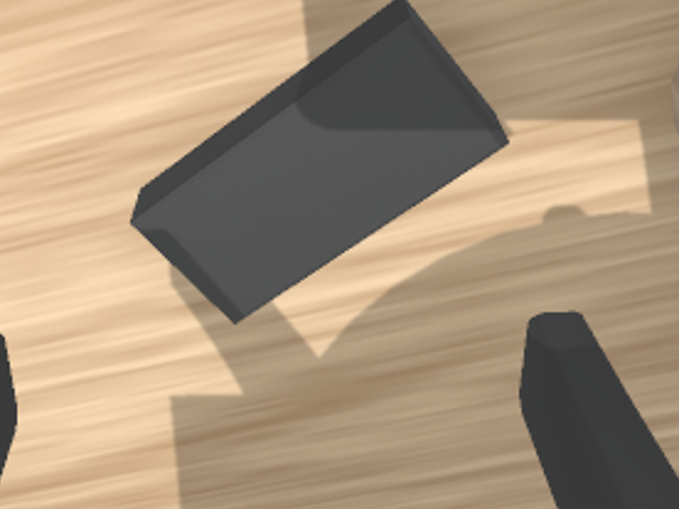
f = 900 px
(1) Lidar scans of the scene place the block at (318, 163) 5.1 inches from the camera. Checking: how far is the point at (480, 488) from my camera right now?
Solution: approximately 7.3 inches
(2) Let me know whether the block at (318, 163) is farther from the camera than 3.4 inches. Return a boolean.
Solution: true
